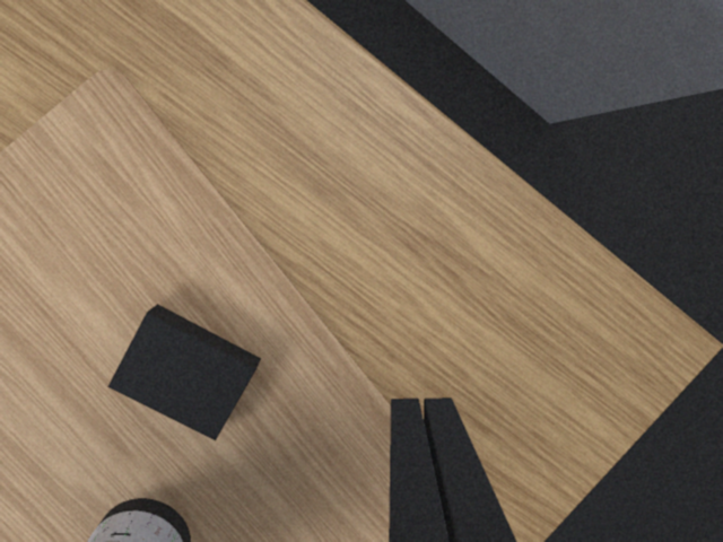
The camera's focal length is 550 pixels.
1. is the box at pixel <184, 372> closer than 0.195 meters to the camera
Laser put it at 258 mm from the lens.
no
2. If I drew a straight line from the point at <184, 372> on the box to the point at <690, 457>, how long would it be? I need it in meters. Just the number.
1.046
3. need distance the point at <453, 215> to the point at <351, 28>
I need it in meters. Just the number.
0.67
